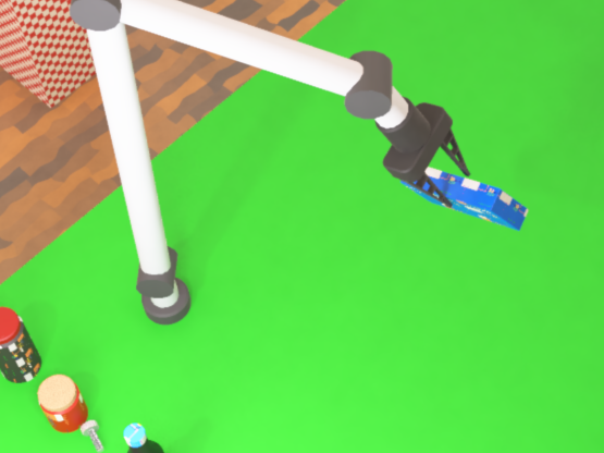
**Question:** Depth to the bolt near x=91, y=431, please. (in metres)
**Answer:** Around 2.24 metres

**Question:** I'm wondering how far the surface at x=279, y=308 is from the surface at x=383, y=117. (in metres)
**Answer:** Around 0.61 metres

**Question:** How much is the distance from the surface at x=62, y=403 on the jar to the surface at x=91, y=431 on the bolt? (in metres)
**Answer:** Around 0.09 metres

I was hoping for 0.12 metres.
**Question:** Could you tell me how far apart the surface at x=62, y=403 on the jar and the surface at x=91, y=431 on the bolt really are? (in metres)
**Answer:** Around 0.09 metres

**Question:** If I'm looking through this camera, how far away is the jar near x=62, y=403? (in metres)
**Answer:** Around 2.19 metres

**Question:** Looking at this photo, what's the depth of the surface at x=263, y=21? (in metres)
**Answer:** Around 3.69 metres

